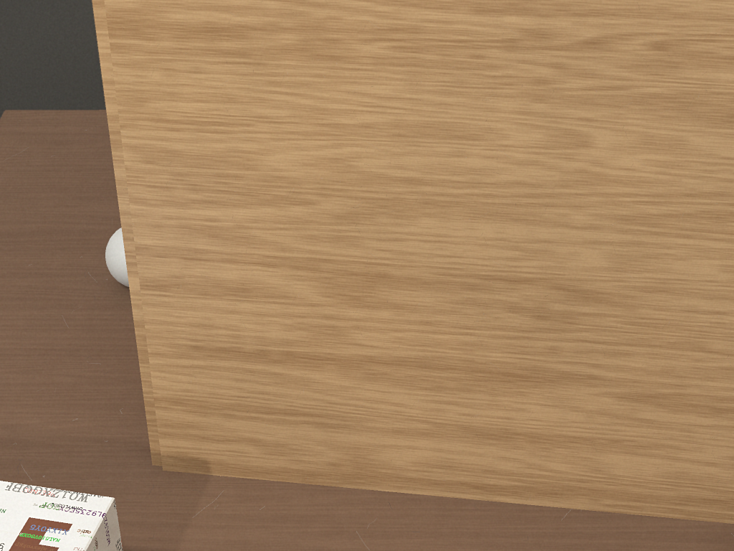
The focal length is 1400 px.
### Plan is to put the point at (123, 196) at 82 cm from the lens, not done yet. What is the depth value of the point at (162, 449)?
Approximately 76 cm

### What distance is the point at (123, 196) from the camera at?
Approximately 68 cm

